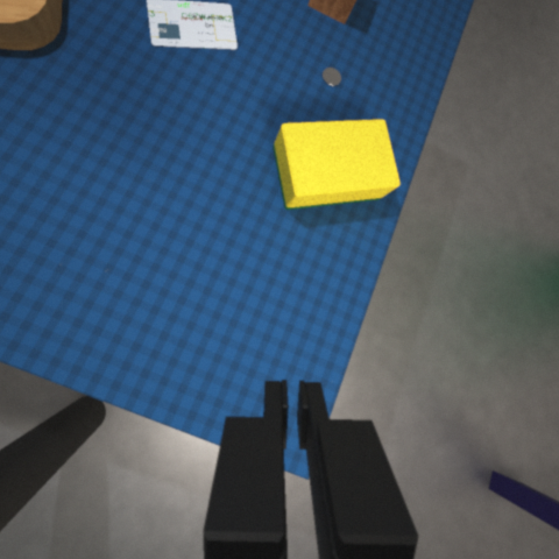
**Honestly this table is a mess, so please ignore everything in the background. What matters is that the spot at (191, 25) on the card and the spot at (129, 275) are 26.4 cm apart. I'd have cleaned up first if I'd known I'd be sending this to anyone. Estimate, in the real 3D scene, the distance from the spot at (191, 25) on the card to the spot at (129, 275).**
26.4 cm

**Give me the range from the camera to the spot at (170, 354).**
approx. 28 cm

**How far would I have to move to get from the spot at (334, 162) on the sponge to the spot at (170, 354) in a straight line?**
approx. 22.5 cm

